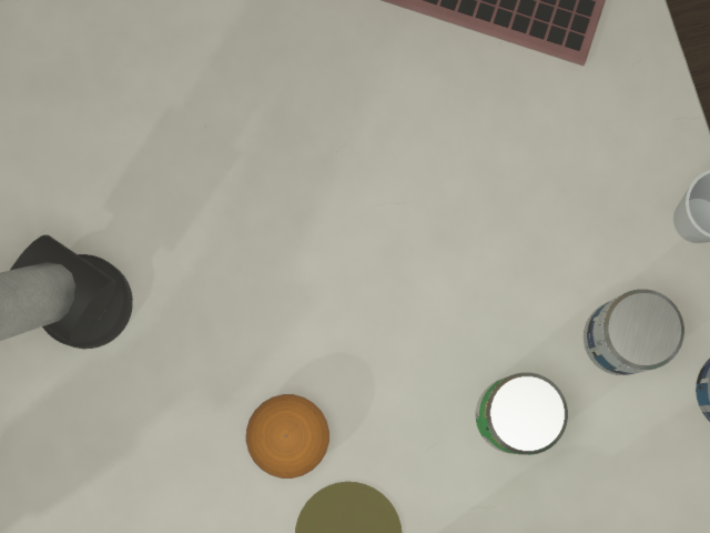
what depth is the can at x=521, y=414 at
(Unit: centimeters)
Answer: 113.6 cm
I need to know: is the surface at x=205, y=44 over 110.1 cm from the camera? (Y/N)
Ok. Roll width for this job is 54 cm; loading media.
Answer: Y
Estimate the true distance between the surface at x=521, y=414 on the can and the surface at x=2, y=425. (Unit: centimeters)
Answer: 50.9 cm
